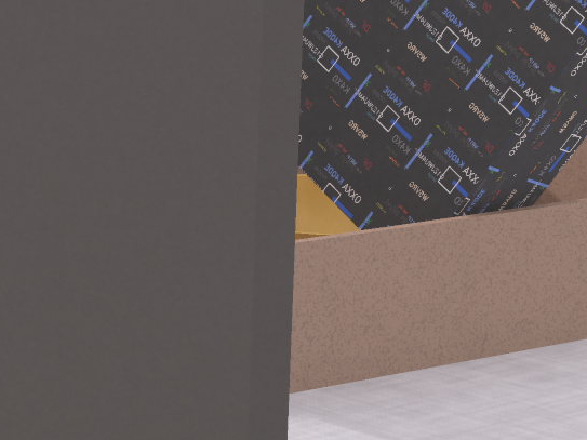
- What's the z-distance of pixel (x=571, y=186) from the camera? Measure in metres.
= 1.96
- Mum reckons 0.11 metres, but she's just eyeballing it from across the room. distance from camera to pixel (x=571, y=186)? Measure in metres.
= 1.96
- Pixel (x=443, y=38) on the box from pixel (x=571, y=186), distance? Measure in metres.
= 0.3
